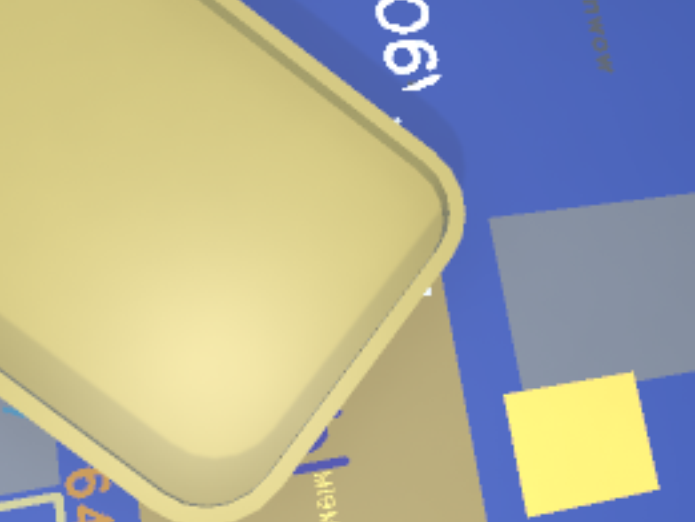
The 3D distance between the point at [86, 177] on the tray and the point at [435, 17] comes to 159 mm.
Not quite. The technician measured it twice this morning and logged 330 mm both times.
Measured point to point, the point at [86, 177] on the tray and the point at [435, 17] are 330 mm apart.
